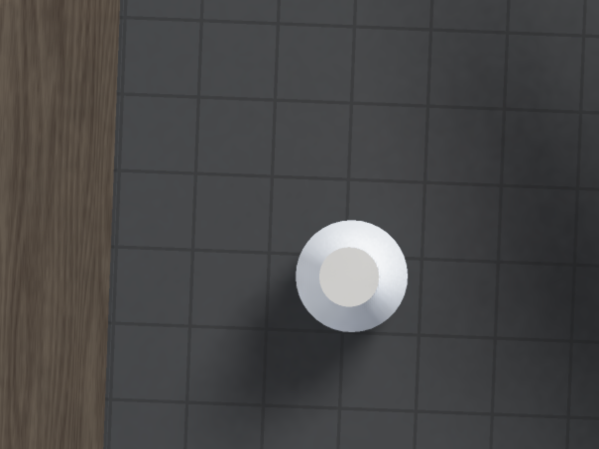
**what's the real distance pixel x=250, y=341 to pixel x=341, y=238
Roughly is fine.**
The distance from pixel x=250, y=341 to pixel x=341, y=238 is 0.2 m.

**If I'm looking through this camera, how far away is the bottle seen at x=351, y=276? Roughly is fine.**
The range from the camera to the bottle seen at x=351, y=276 is 1.3 m.

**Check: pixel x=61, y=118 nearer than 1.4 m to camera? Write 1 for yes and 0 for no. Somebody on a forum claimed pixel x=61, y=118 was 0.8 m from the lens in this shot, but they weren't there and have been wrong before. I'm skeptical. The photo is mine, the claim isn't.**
0

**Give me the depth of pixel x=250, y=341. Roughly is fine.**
The camera sees pixel x=250, y=341 at a depth of 1.5 m.

